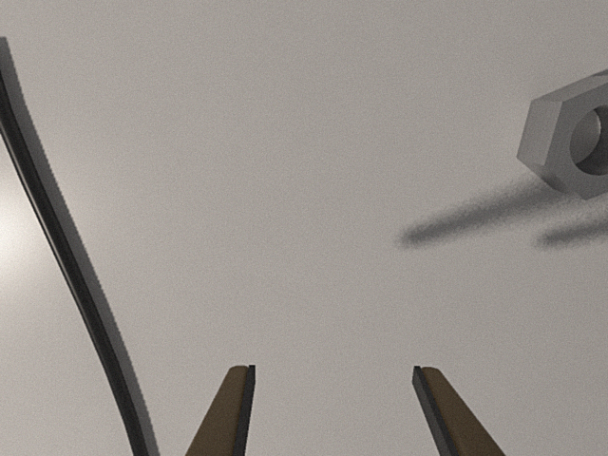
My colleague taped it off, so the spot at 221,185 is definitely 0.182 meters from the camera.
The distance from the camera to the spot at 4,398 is 0.214 meters.
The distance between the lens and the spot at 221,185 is 0.182 meters.
